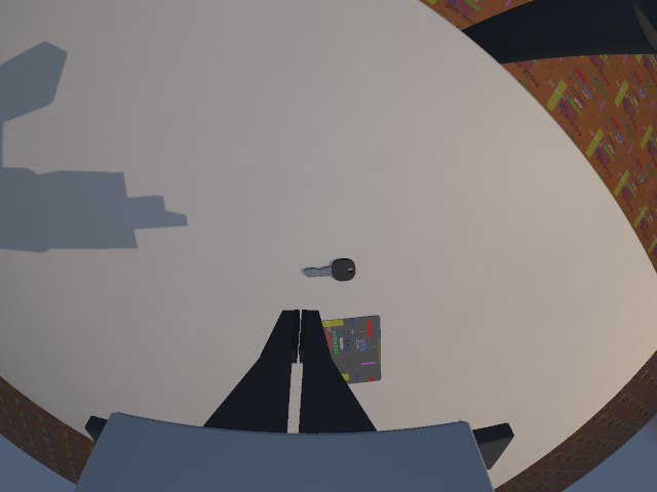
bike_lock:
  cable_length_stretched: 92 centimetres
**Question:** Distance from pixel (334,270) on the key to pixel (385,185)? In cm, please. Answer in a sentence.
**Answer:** The distance from pixel (334,270) on the key to pixel (385,185) is 7.6 centimetres.

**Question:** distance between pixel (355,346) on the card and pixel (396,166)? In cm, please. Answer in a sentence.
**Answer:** Measured point to point, pixel (355,346) on the card and pixel (396,166) are 16.5 centimetres apart.

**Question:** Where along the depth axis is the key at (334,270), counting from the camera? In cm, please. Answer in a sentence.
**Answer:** The distance from the camera to the key at (334,270) is 25.2 centimetres.

